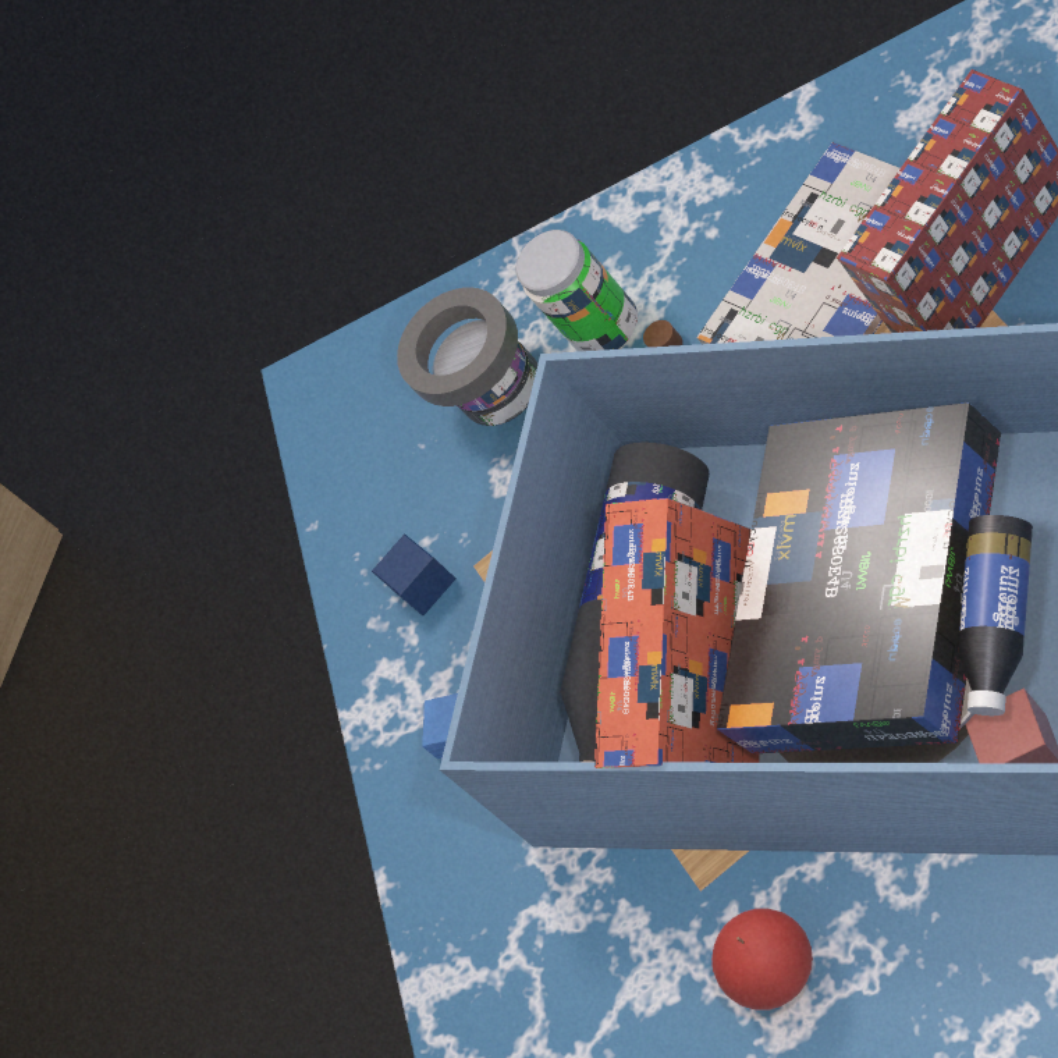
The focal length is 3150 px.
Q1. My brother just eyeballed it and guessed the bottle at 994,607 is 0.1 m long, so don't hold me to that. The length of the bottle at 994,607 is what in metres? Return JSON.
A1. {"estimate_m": 0.16}

